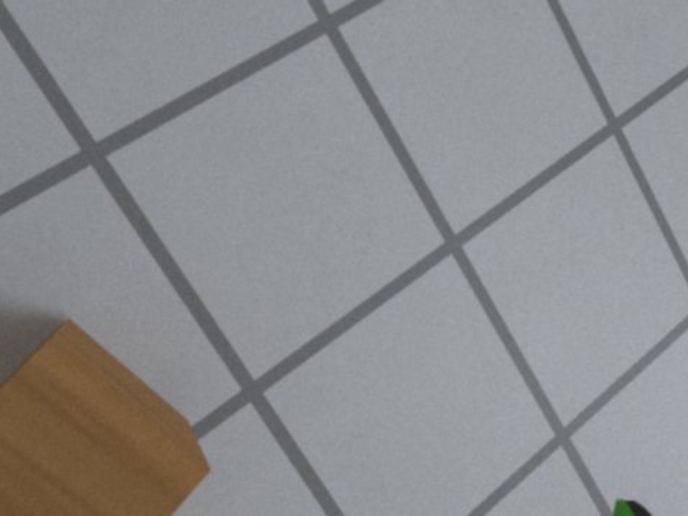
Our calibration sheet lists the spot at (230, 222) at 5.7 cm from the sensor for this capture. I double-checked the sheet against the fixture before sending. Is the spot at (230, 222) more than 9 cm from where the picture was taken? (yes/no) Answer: no
